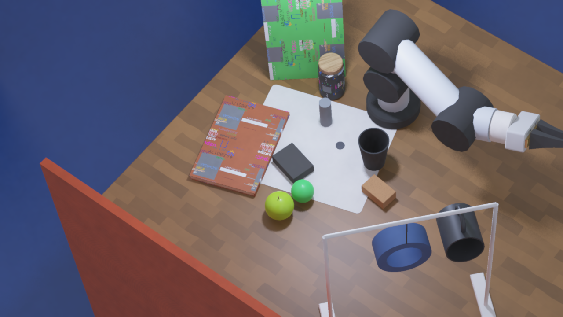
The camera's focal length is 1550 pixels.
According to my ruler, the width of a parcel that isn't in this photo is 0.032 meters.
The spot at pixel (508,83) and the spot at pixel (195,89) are 1.3 meters apart.
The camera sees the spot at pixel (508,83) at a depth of 3.7 meters.
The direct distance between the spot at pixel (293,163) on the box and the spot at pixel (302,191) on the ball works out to 0.1 meters.
